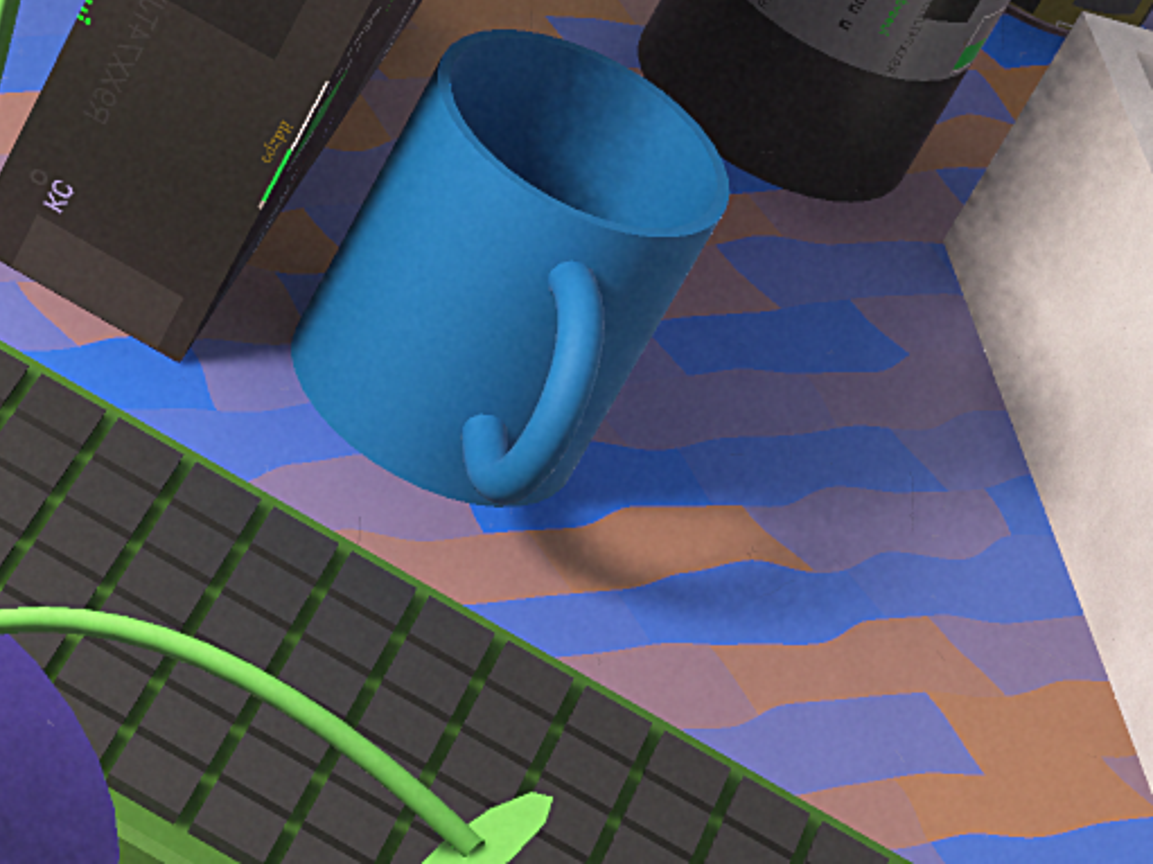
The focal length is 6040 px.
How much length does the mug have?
11 cm
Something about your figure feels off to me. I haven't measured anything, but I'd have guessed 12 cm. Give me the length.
11 cm
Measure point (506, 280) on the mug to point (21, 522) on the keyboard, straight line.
13 cm
